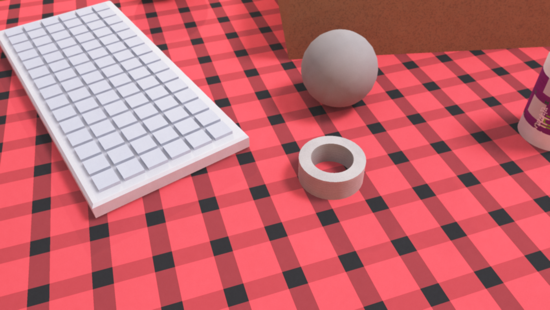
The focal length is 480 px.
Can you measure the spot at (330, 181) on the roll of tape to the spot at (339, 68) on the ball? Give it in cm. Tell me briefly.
About 10.1 cm.
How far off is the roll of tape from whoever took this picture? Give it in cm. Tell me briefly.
Roughly 34.3 cm from the viewpoint.
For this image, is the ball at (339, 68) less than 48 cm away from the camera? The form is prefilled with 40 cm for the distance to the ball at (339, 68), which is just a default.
yep
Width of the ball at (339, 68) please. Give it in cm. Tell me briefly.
Probably around 6.4 cm.
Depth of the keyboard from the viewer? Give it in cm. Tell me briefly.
41.4 cm from the camera.
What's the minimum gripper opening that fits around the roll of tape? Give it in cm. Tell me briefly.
Approximately 4.8 cm.
